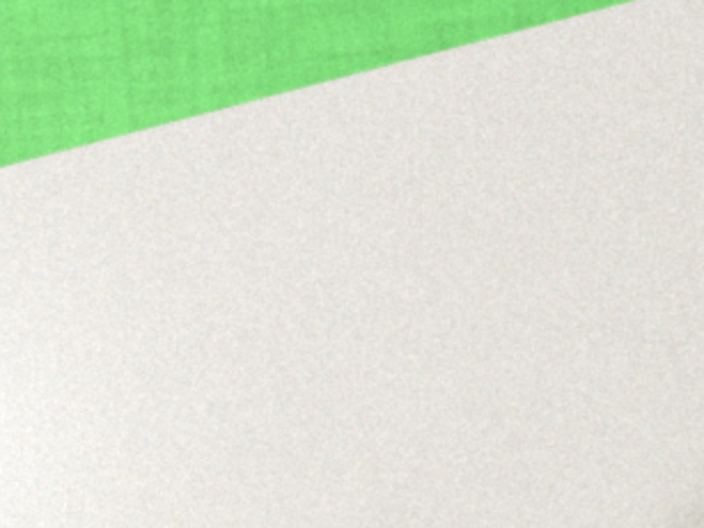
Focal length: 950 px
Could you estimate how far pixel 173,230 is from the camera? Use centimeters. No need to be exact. 22
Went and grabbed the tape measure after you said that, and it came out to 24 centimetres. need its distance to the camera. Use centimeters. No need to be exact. 24
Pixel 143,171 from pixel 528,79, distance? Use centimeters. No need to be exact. 9
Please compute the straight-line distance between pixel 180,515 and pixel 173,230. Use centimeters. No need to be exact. 7
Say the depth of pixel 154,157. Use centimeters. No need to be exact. 24
